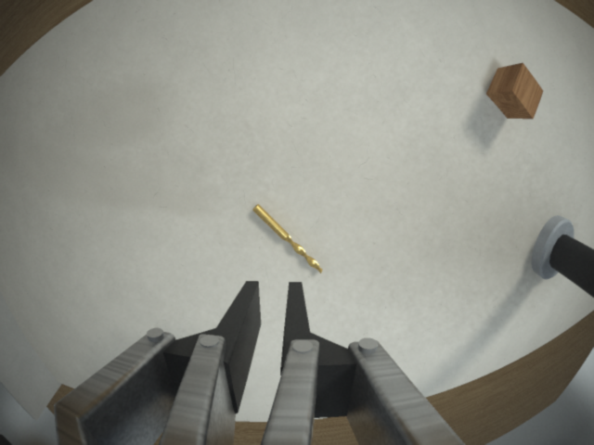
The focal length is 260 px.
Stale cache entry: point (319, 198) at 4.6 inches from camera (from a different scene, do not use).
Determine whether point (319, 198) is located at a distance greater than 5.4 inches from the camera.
Yes.
